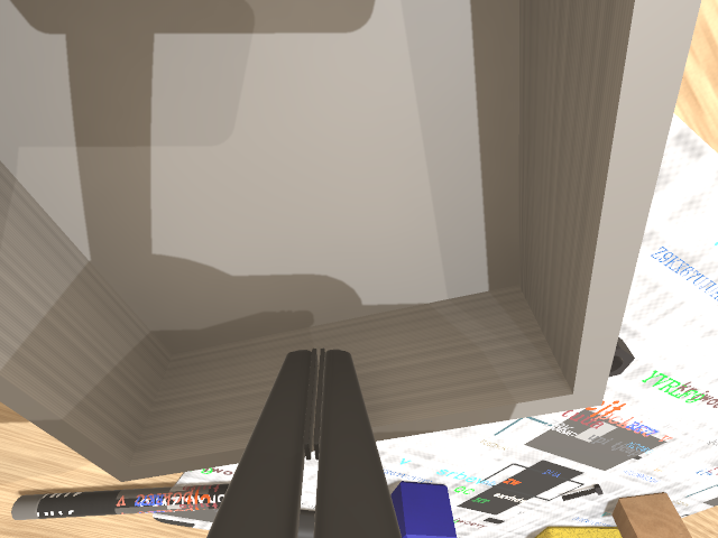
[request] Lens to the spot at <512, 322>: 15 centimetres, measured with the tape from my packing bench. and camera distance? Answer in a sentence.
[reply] It's 15 centimetres away.
